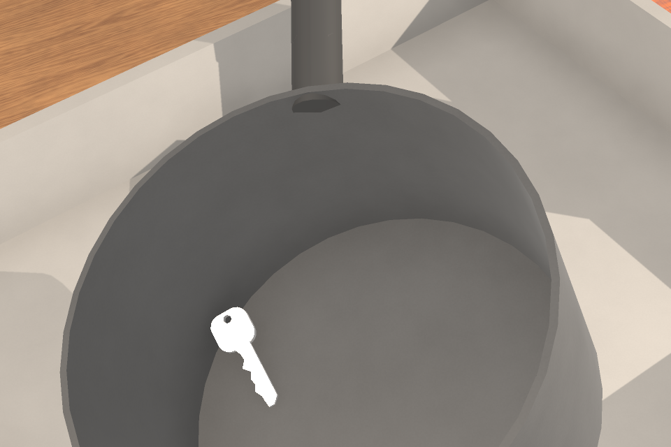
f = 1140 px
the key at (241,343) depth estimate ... 546 mm
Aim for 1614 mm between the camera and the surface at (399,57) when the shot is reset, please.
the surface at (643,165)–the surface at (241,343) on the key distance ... 291 mm
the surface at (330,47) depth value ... 482 mm
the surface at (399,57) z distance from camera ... 769 mm
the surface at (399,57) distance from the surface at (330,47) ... 293 mm
